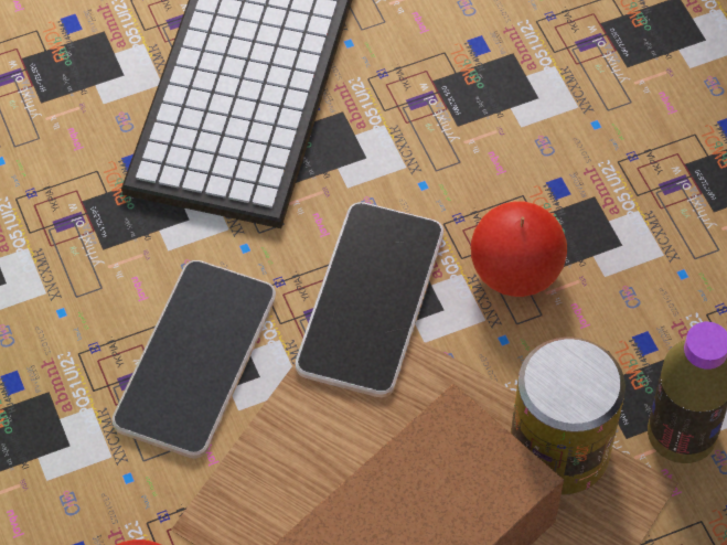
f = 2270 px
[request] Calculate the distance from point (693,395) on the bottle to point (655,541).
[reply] Point (693,395) on the bottle and point (655,541) are 0.12 m apart.
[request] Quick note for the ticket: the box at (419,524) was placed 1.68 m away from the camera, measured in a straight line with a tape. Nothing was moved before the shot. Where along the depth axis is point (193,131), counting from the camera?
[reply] Point (193,131) has a depth from the camera of 1.93 m.
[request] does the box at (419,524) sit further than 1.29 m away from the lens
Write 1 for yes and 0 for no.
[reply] 1
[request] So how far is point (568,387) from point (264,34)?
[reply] The segment joining point (568,387) and point (264,34) has a length of 0.48 m.
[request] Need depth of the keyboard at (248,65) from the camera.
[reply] The camera is separated from the keyboard at (248,65) by 1.97 m.
